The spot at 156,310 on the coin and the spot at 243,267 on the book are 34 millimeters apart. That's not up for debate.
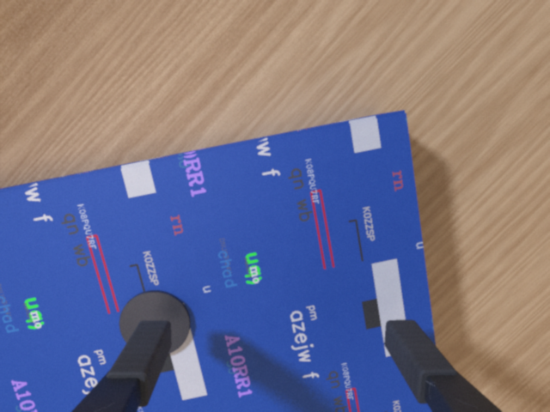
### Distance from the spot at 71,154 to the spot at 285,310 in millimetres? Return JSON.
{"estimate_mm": 104}

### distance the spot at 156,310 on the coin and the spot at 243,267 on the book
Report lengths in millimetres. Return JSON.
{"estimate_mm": 34}

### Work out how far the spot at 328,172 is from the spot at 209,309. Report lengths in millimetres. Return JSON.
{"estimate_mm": 65}

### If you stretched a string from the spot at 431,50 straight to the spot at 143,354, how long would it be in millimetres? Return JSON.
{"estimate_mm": 151}

